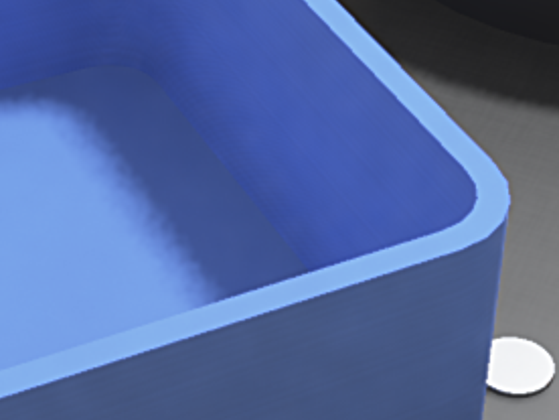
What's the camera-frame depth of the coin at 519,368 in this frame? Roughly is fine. 0.52 m
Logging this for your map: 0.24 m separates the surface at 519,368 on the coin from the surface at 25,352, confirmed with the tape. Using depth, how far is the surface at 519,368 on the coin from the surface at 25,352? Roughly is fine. 0.24 m
